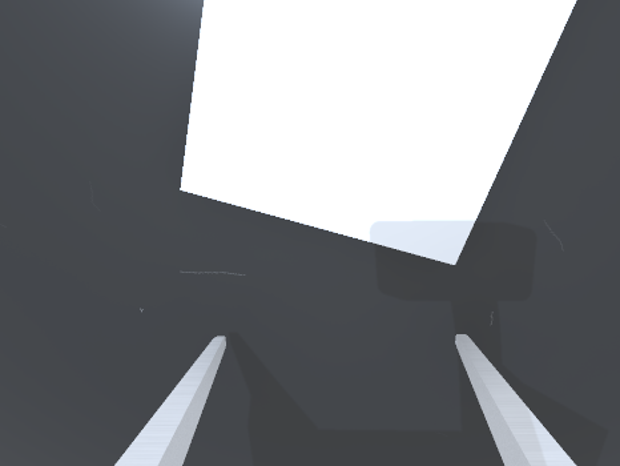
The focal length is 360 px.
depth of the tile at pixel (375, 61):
3.7 inches.
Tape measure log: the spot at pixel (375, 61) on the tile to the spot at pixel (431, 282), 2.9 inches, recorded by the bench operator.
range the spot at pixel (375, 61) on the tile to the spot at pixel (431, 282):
2.9 inches.
